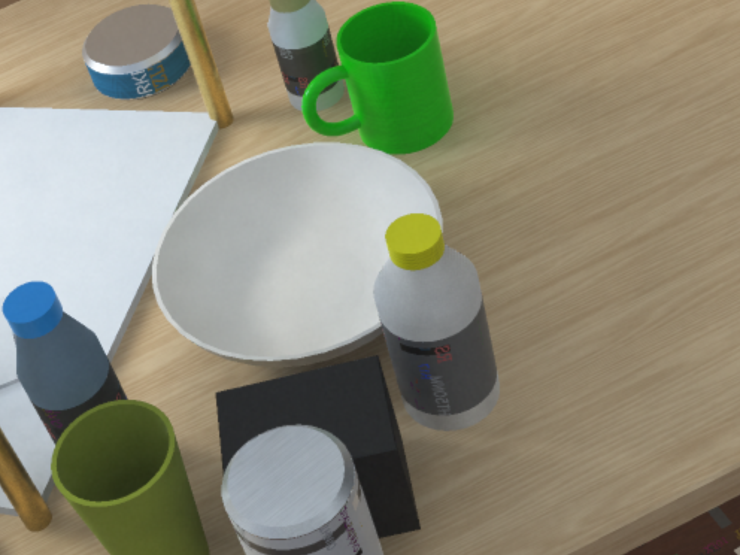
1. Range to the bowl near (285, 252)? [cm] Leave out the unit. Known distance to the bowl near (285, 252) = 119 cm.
119
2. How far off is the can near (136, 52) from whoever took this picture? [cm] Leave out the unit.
135
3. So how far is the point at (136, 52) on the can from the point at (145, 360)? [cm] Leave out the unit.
35
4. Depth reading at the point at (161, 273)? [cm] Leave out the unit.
114
